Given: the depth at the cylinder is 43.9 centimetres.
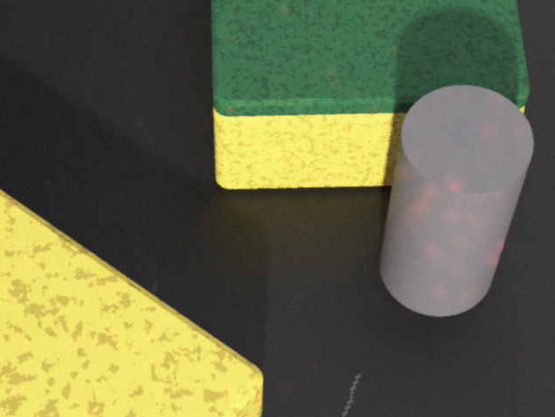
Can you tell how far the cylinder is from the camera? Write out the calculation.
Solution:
Depth: about 43.9 cm (as stated)
Answer: 43.9 cm
